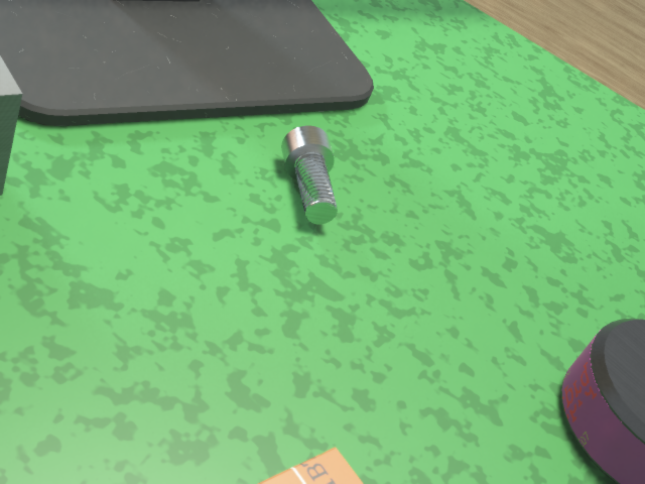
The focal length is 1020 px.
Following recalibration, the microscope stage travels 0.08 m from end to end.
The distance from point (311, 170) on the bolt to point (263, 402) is 0.13 m.
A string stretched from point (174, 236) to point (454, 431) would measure 0.15 m.
